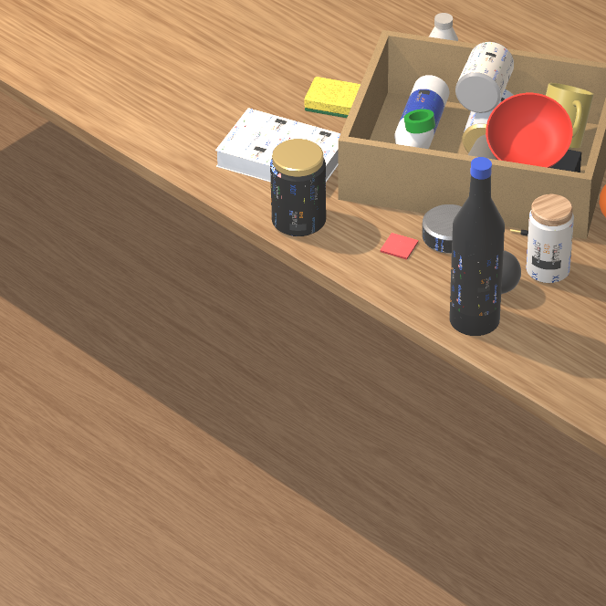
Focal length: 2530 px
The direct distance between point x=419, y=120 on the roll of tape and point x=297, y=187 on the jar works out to 25cm.
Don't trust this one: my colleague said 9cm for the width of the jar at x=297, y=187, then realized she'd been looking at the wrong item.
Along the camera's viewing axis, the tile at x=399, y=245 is 393cm out.
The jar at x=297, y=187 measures 8cm across.
